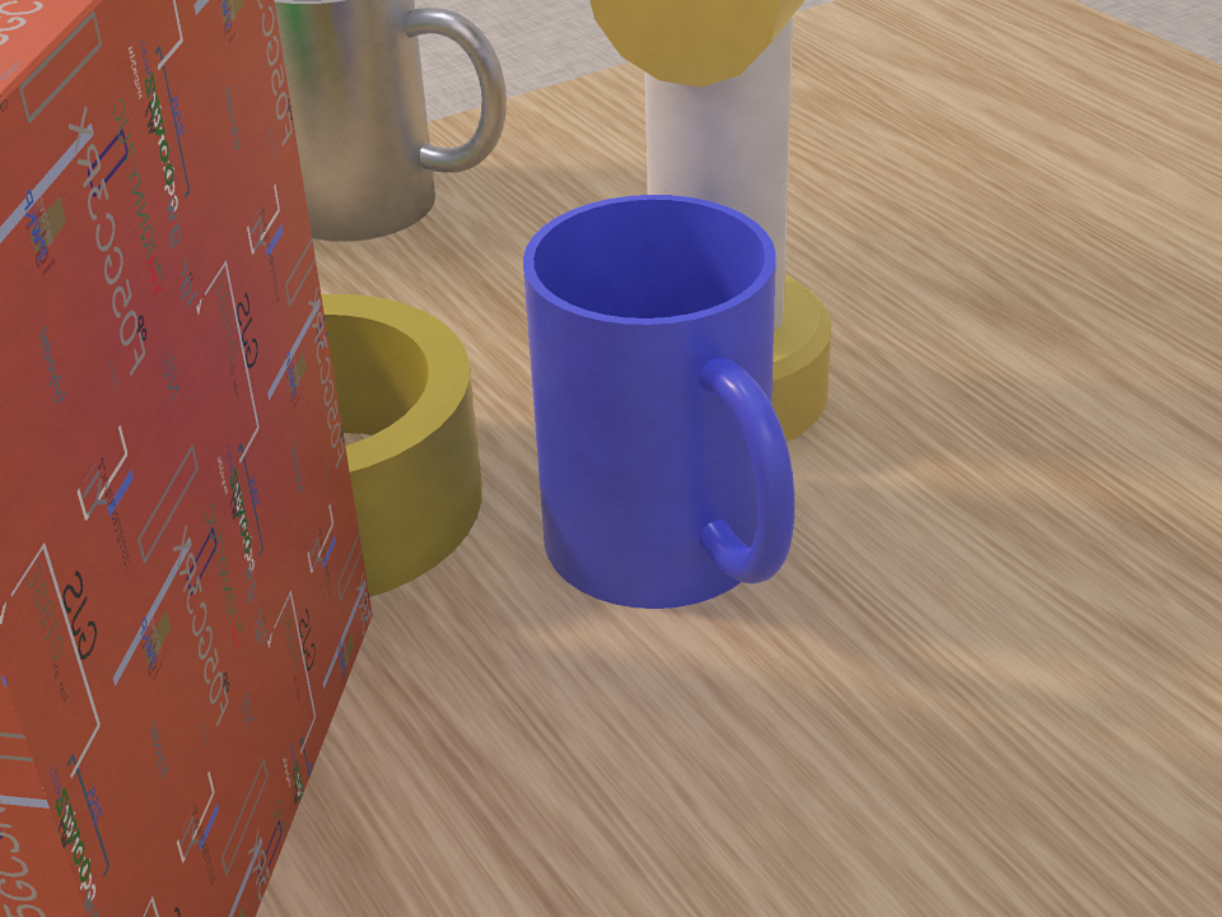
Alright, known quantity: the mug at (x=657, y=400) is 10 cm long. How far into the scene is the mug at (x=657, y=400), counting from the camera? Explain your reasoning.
True span = 10.0 cm (given)
Opposite edges: (644, 195), (676, 607)
Span in pixels = sqrt((676 - 644)**2 + (607 - 195)**2) = 413 px
Focal length ~ 1710 px
Depth = focal length * true span / span in pixels = 1710 * 10.0 / 413 = 41.4 cm
